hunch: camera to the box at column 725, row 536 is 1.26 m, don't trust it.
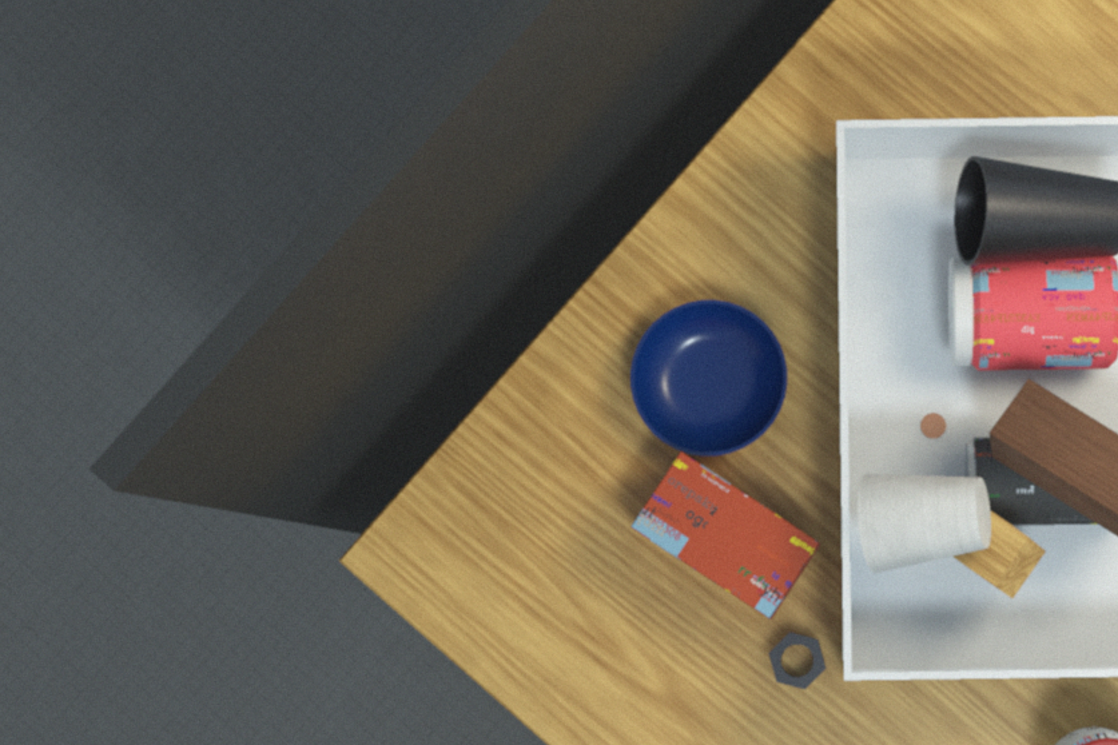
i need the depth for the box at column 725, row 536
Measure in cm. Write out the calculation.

Physical span ~ 12.1 cm
Opposite edges: (656, 490), (795, 581)
Apparent span = sqrt((795 - 656)**2 + (581 - 490)**2) = 166 px
Focal length ~ 2350 px
Distance = focal length * physical span / apparent span = 2350 * 12.1 / 166 = 171.3 cm
